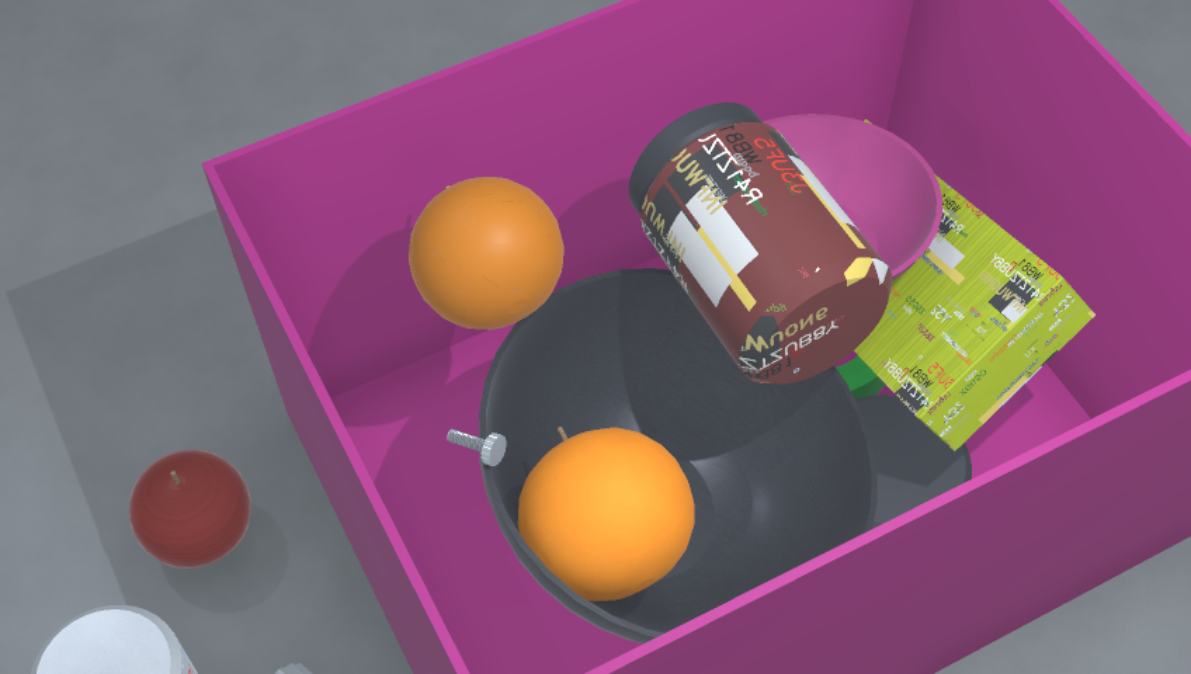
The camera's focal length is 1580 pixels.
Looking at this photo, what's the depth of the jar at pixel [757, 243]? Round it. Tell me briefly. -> Estimated at 68 centimeters.
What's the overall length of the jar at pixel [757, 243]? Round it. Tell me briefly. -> Somewhere around 13 centimeters.
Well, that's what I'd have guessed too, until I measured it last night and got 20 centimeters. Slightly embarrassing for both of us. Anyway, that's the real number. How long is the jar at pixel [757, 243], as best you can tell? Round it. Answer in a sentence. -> It's 20 centimeters long.
